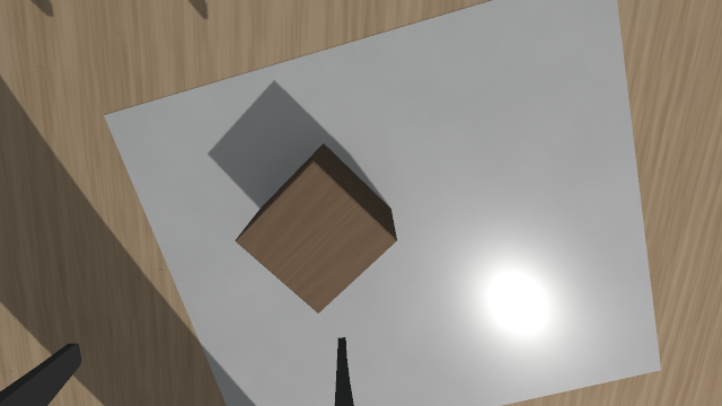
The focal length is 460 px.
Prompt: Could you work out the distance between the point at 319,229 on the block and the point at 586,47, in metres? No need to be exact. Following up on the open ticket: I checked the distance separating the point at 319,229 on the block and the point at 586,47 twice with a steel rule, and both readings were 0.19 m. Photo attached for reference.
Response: 0.19 m

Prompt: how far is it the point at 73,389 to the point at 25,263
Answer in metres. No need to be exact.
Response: 0.1 m

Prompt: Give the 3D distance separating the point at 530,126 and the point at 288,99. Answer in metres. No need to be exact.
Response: I get 0.15 m.

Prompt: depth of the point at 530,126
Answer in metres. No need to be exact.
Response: The depth is 0.28 m.

